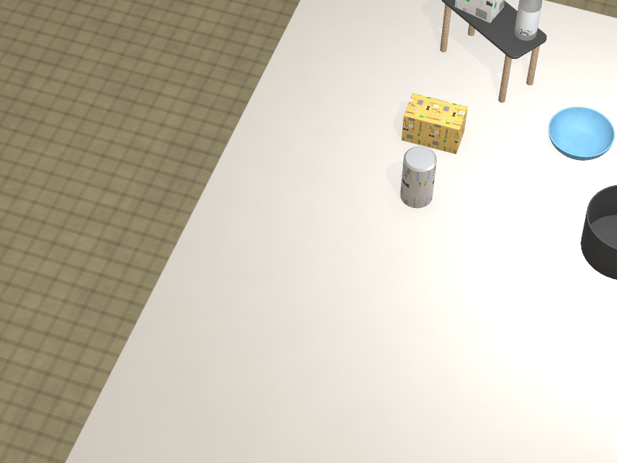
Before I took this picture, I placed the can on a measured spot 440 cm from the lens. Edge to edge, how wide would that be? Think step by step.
Depth: about 440.0 cm (given)
Opposite edges: (402, 175), (434, 179)
Size in pixels = sqrt((434 - 402)^2 + (179 - 175)^2) = 32 px
Focal length: about 1570 px
Real size = depth * size in pixels / focal length = 440.0 * 32 / 1570 = 9.0 cm
